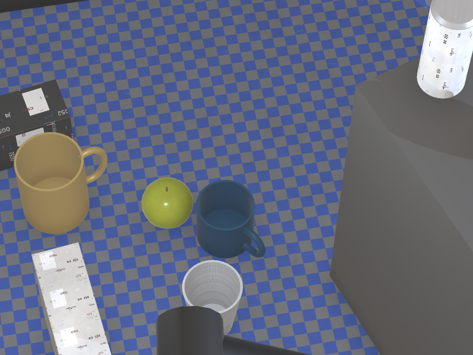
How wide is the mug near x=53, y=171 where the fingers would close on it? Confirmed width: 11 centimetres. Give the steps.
Physical size ~ 11.0 cm (from the question)
There's nothing to calculate: the width is 11.0 cm.
